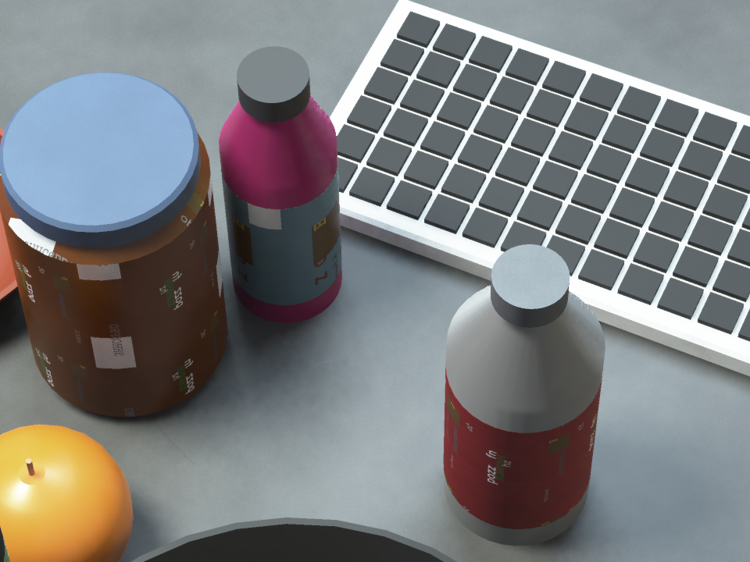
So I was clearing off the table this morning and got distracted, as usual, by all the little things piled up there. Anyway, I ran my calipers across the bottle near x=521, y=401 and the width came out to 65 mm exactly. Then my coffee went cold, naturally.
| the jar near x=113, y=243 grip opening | 92 mm |
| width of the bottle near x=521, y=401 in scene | 65 mm |
